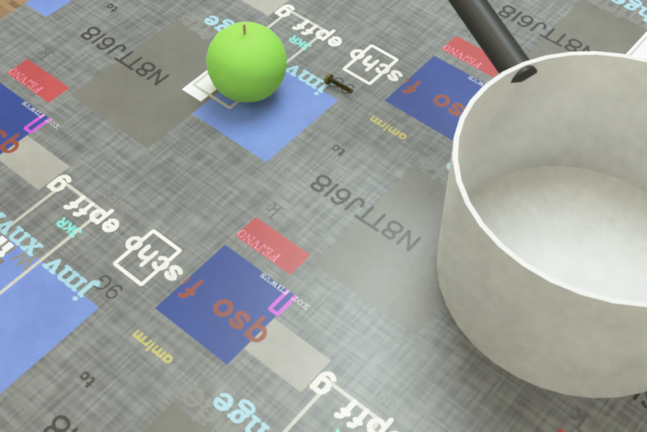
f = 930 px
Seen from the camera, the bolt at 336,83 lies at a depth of 753mm.
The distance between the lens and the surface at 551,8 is 822mm.
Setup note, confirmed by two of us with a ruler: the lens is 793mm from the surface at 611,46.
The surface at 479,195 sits 687mm from the camera.
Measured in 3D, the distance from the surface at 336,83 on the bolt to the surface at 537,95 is 178mm.
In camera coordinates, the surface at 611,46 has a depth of 793mm.
